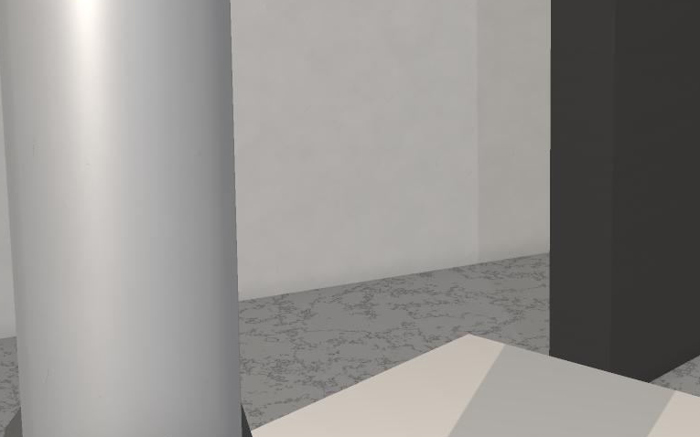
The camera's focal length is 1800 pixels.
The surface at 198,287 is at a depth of 49.1 centimeters.
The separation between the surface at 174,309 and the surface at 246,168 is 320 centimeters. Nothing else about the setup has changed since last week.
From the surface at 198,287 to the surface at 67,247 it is 3.5 centimeters.
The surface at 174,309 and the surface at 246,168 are 320 centimeters apart.
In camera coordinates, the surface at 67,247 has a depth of 45.5 centimeters.
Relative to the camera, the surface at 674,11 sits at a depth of 307.6 centimeters.
